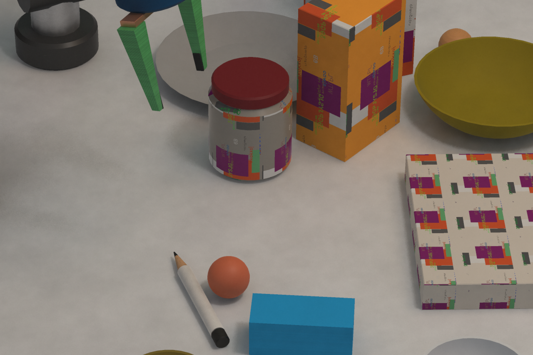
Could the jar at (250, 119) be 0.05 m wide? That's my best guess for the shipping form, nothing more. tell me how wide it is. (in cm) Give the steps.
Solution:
Depth ≈ 210.8 cm
Edge pixels: (208, 119), (291, 119)
Size in pixels = 291 - 208 = 83 px
Focal length ≈ 2060 px
True size = depth · size in pixels / focal length = 210.8 · 83 / 2060 = 8.5 cm
